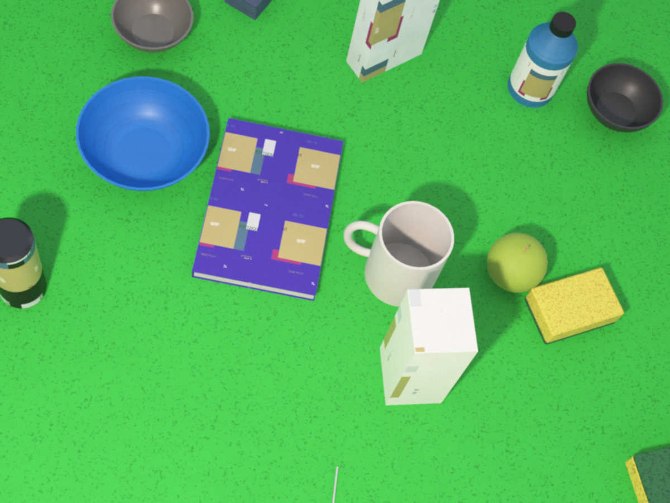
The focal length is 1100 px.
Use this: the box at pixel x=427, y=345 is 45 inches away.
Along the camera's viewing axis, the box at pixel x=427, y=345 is 45 inches out.
